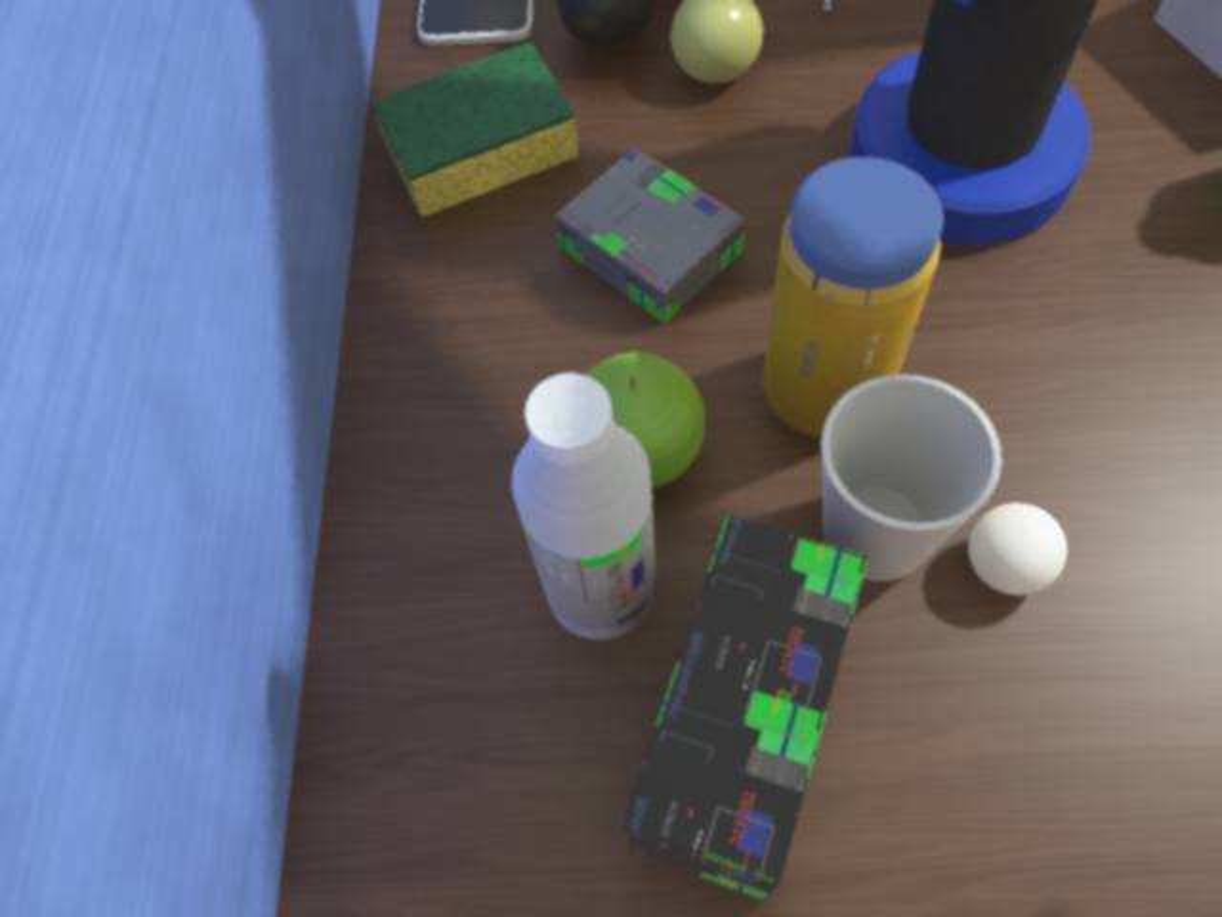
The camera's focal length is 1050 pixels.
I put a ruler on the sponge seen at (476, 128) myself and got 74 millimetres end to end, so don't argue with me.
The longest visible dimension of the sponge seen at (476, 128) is 74 millimetres.
